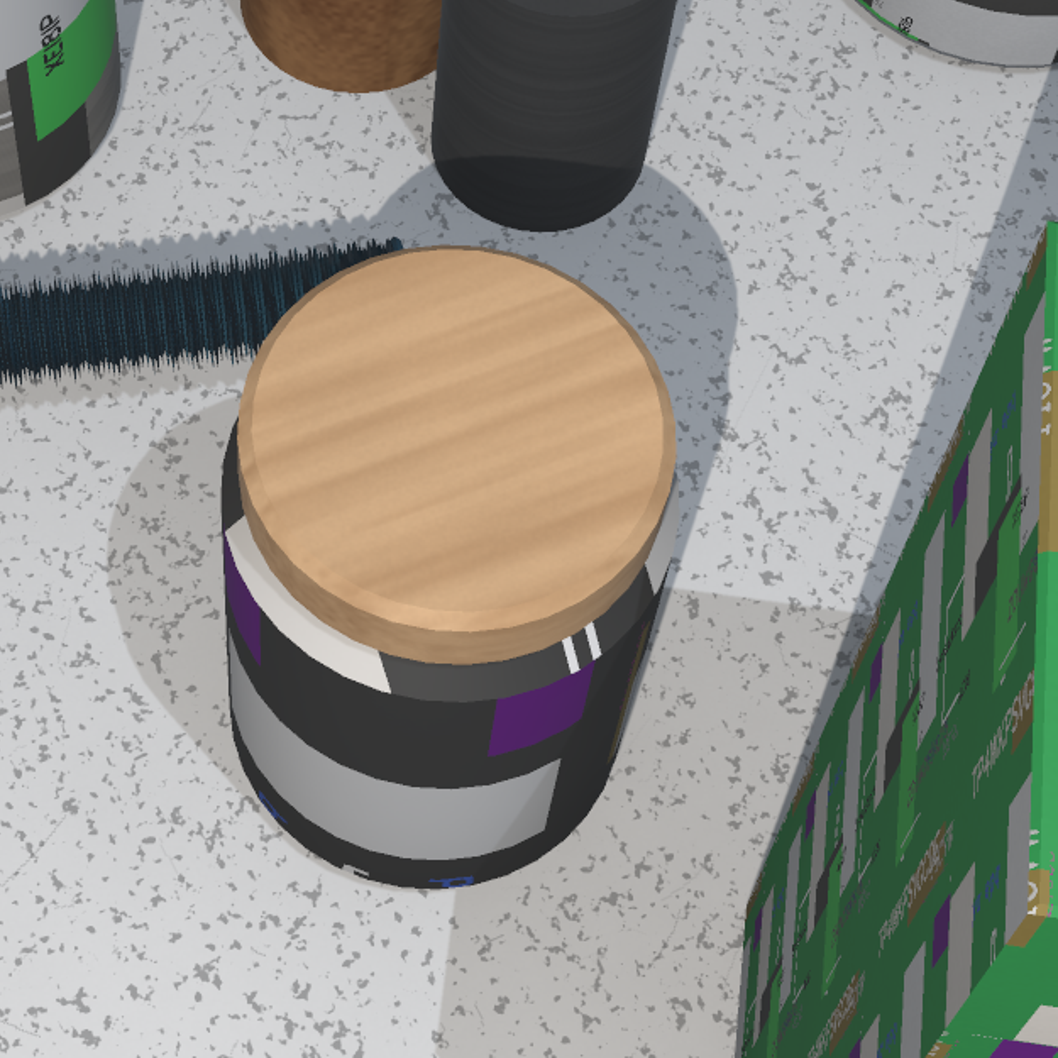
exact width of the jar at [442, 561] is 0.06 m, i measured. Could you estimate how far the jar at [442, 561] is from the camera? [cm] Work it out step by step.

Actual size ≈ 6.0 cm (given)
Edges: (224, 567), (667, 567)
Apparent size = 667 - 224 = 443 px
Focal length ≈ 2870 px
Depth = focal length * actual size / apparent size = 2870 * 6.0 / 443 = 38.9 cm
